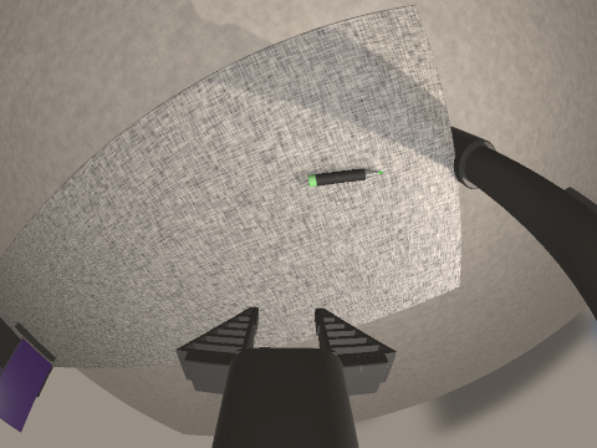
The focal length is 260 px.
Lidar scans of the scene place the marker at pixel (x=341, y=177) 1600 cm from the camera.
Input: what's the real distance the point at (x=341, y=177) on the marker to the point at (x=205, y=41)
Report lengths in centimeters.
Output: 108.2 cm.
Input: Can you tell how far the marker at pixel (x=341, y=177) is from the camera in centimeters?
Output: About 37 cm, going by the photo. Is 1600 cm a typo?
